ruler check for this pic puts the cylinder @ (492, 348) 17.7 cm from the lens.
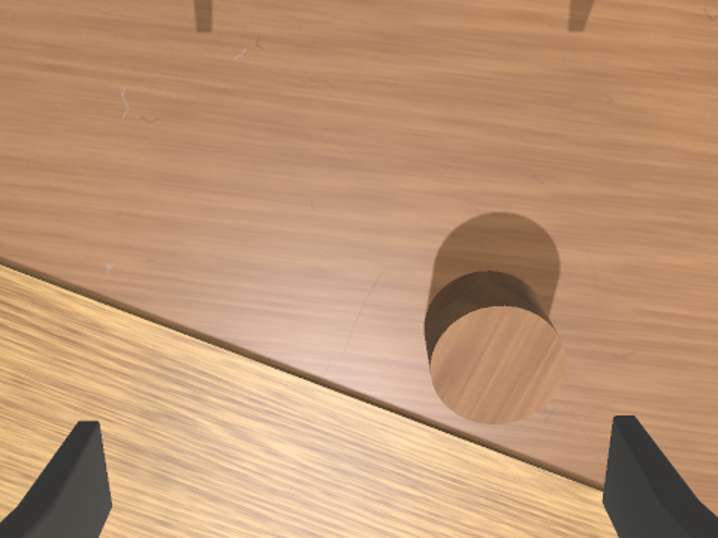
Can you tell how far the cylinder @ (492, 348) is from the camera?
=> 17.7 cm
